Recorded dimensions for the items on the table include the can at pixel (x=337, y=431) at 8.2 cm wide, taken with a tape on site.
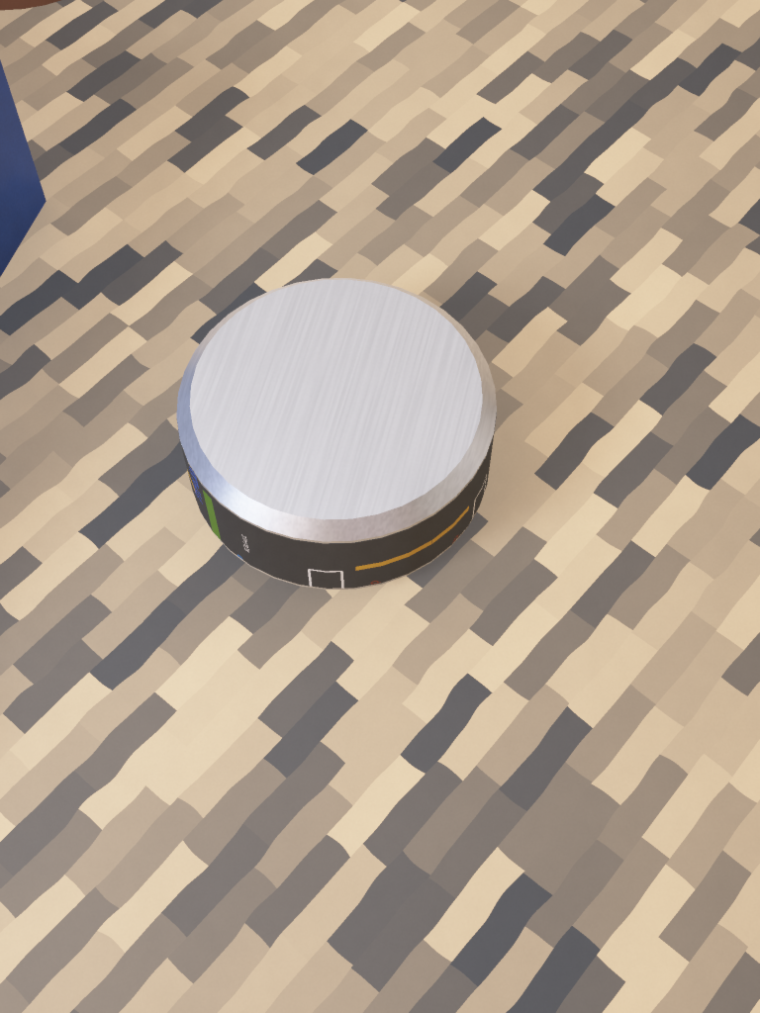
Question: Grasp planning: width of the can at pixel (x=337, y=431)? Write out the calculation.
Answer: Actual size ~ 8.2 cm (from the question)
No estimate is needed, so the answer is 8.2 cm.
